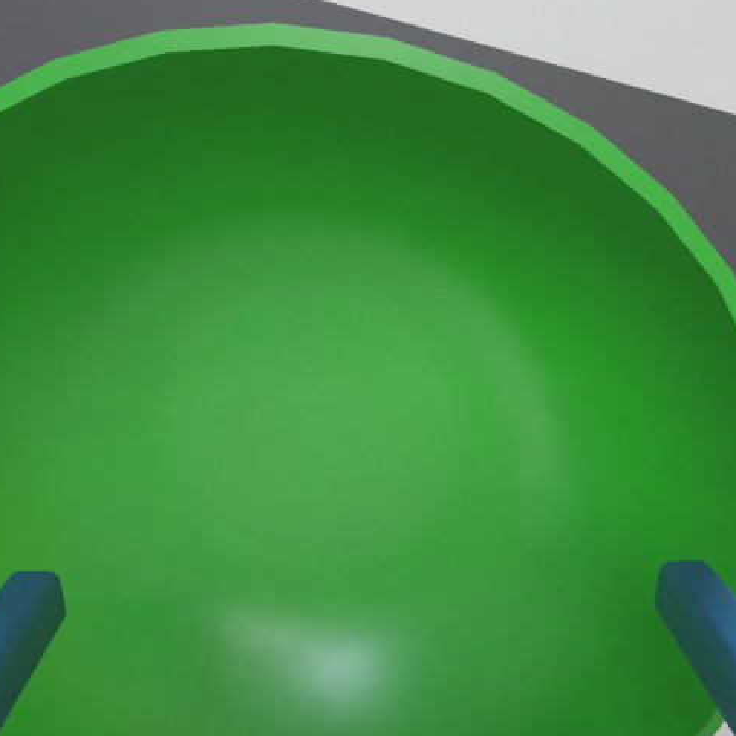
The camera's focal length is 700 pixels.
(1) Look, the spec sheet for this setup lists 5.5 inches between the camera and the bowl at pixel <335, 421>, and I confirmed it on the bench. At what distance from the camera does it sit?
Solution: 5.5 inches.
